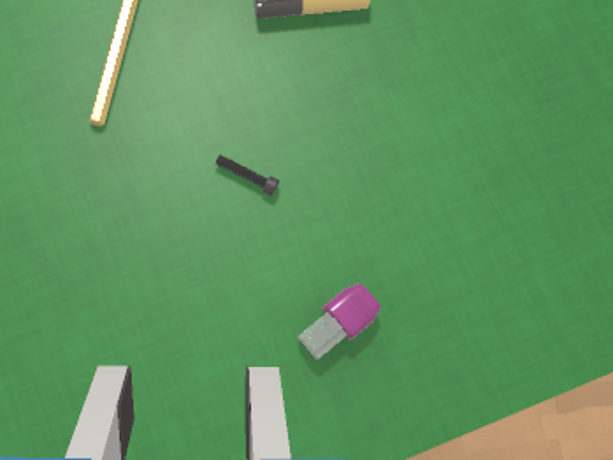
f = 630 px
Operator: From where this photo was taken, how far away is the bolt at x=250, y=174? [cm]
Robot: Approx. 26.4 centimetres
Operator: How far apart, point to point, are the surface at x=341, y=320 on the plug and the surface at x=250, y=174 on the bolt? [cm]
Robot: Approx. 7.1 centimetres
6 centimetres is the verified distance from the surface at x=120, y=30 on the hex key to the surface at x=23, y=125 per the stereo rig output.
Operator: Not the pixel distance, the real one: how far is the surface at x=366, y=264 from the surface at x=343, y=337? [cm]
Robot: Approx. 3.5 centimetres
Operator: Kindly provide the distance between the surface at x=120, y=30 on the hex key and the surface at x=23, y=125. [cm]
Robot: 6 centimetres
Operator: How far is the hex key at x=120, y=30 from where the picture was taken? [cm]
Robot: Approx. 27.4 centimetres
